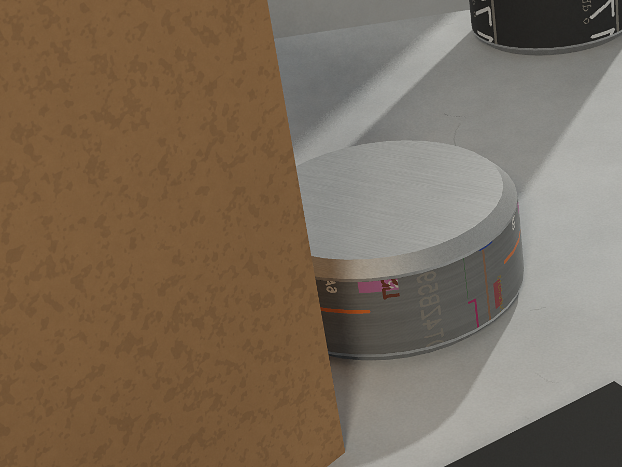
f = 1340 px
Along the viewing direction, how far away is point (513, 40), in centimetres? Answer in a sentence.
In camera coordinates, point (513, 40) has a depth of 57.9 centimetres.
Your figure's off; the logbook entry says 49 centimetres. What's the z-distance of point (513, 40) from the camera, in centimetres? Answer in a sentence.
In camera coordinates, point (513, 40) has a depth of 49 centimetres.
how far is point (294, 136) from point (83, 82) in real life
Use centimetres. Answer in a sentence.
In the real scene, point (83, 82) and point (294, 136) are separated by 23.6 centimetres, point to point.
